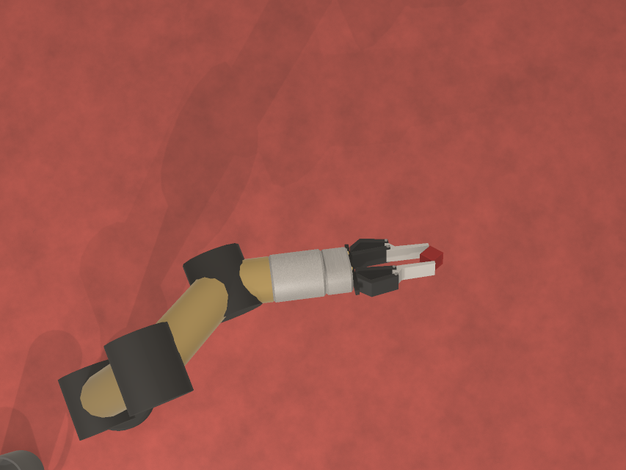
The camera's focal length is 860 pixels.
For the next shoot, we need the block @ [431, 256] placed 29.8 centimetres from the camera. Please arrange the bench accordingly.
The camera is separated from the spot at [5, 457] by 132.6 centimetres.
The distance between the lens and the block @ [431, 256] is 123.2 centimetres.
